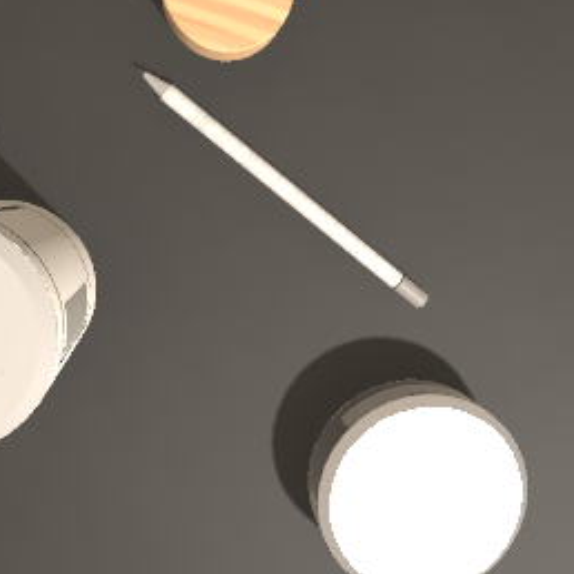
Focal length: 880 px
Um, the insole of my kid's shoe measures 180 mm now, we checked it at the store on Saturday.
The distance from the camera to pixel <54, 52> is 339 mm.
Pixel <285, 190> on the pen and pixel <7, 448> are 153 mm apart.
